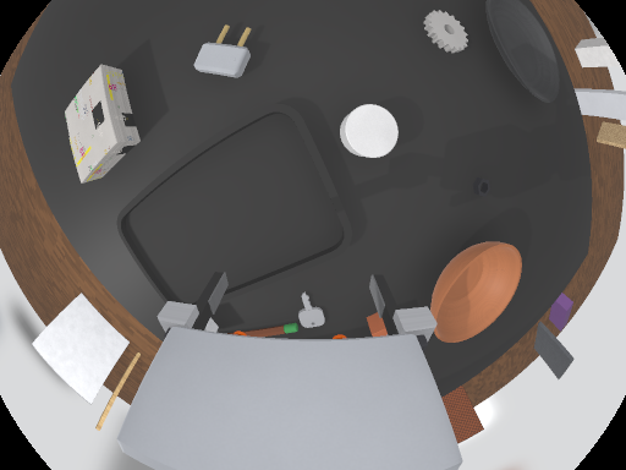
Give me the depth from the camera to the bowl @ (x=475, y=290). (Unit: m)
~0.204 metres
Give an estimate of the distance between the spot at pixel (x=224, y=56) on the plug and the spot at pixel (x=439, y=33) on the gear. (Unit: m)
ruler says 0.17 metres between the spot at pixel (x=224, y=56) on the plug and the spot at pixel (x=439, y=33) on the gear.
0.17 metres
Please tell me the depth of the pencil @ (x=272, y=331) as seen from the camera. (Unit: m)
~0.205 metres
